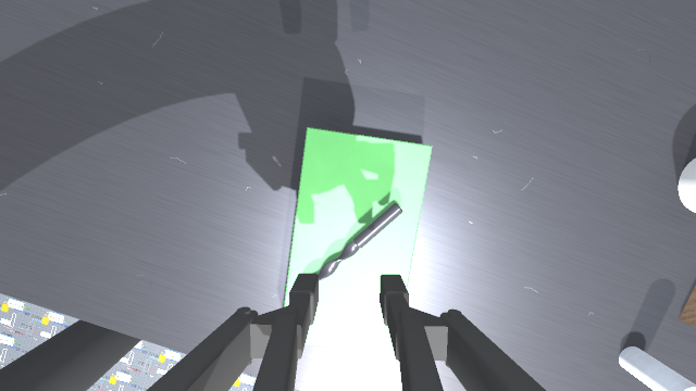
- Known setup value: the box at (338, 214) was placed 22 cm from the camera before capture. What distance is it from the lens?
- 22 cm.
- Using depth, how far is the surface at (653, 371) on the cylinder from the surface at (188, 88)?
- 40.9 cm.
